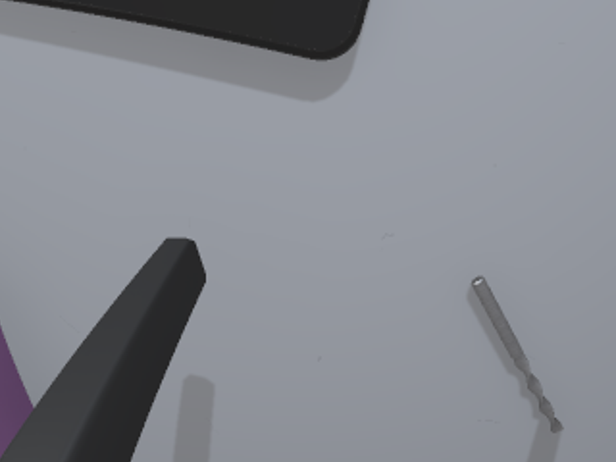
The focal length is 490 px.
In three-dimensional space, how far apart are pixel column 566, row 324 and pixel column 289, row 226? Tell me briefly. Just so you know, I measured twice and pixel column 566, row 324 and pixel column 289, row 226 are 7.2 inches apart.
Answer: No need to estimate: it's 7.2 inches.
